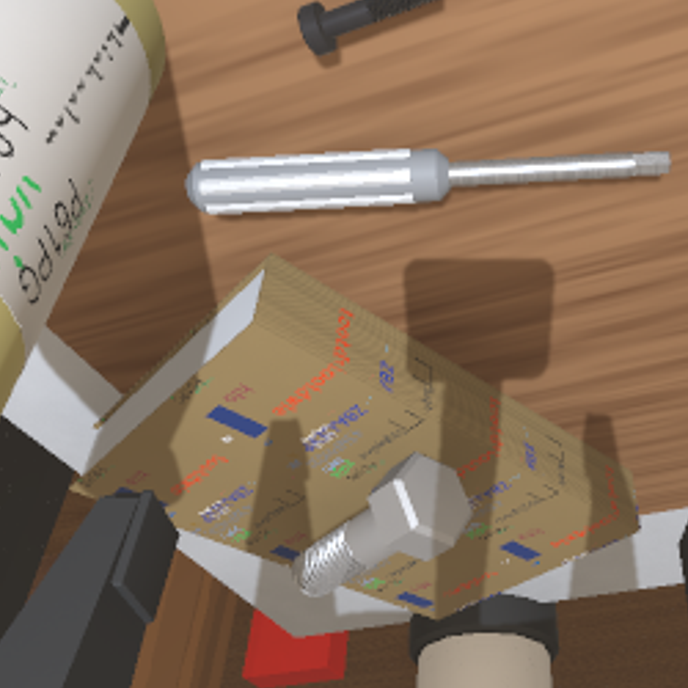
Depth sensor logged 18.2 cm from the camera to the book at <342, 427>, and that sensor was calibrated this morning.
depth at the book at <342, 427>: 18.2 cm
